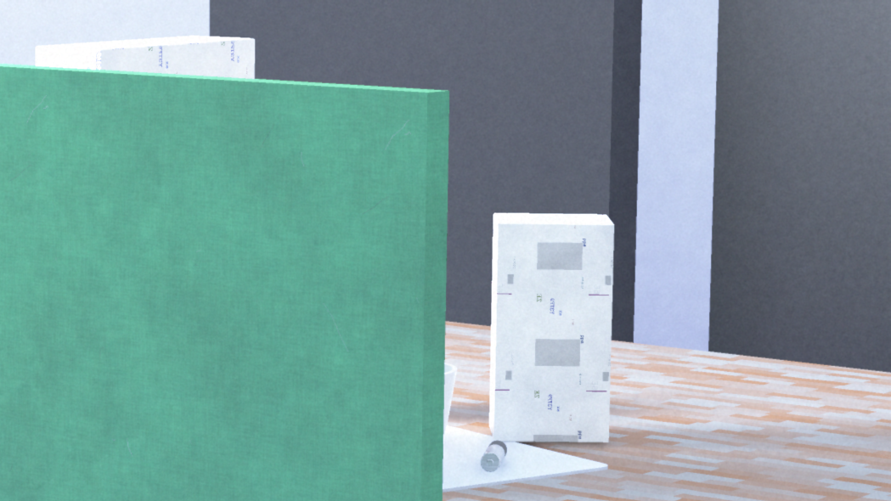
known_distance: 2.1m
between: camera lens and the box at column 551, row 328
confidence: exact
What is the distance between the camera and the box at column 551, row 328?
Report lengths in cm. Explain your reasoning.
Depth ≈ 210.0 cm (your figure)
So the depth is 210.0 cm.
